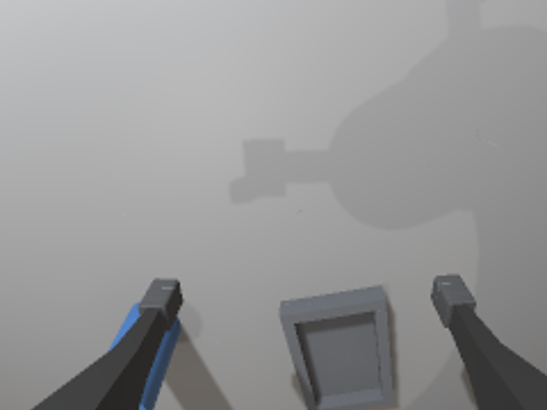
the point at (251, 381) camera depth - 26.9 cm
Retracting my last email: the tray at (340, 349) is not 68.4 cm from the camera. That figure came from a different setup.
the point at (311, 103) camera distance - 19 cm
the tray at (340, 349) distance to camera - 24.8 cm
